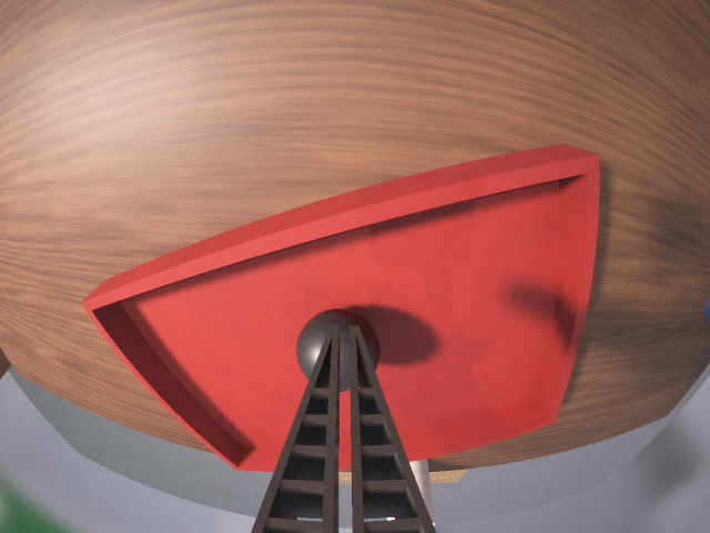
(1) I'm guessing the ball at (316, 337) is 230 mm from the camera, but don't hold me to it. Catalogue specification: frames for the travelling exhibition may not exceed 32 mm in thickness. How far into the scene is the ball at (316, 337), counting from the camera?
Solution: 137 mm
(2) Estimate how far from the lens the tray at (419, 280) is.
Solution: 156 mm
